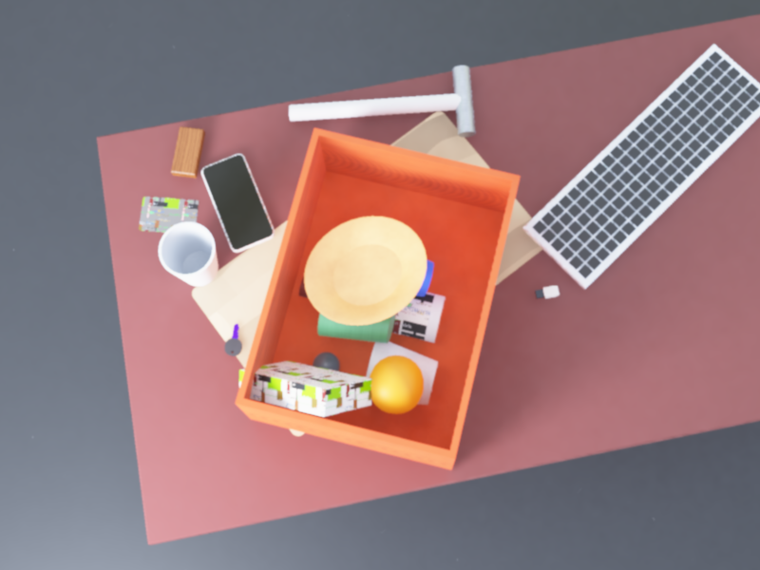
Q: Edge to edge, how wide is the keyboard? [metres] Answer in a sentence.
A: The width of the keyboard is 0.13 m.
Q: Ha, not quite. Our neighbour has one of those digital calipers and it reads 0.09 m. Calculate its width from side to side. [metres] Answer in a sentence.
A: Measured across, the keyboard comes to 0.09 m.
